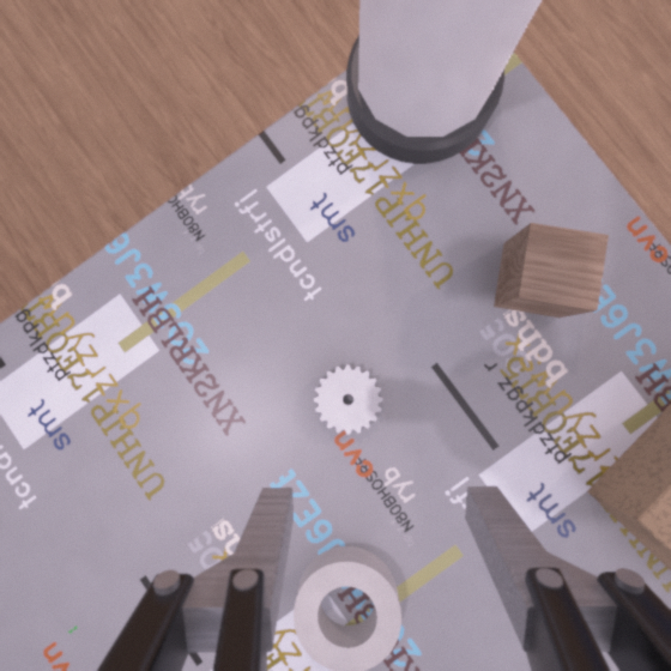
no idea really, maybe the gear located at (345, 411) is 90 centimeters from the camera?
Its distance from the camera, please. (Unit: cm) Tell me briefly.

Maybe 24.3 cm.

